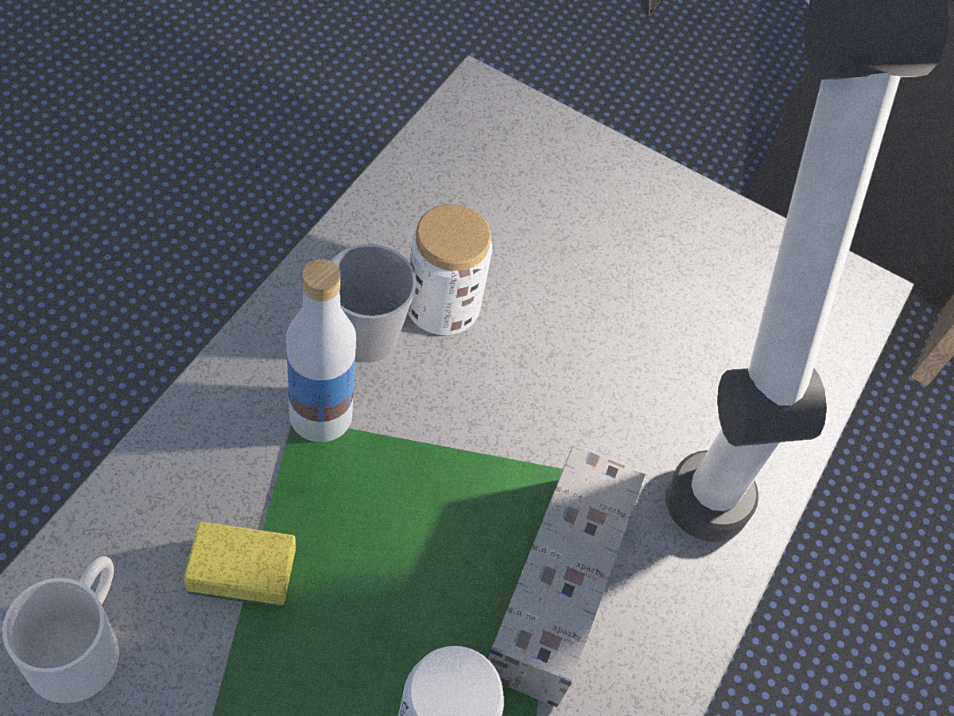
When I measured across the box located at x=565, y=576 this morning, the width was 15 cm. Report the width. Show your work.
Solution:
Physical span ≈ 15.0 cm, as given
So the width is 15.0 cm.
